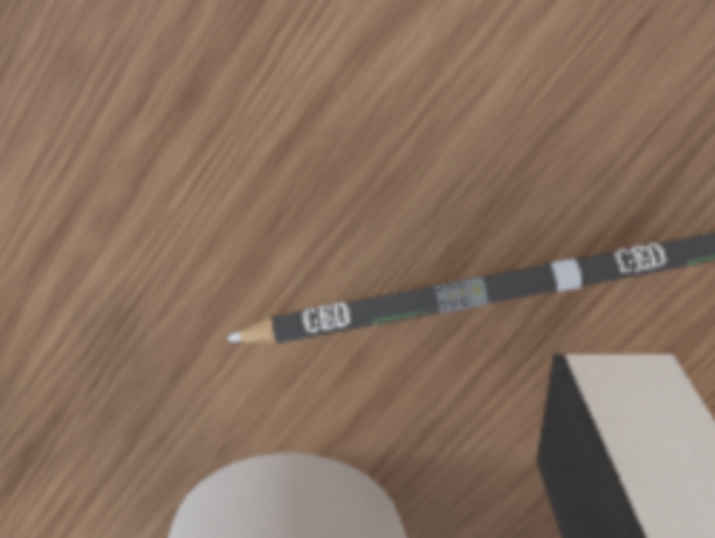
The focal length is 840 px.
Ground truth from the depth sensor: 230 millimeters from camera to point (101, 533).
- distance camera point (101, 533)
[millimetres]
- 230 millimeters
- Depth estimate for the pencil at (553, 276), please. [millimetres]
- 192 millimeters
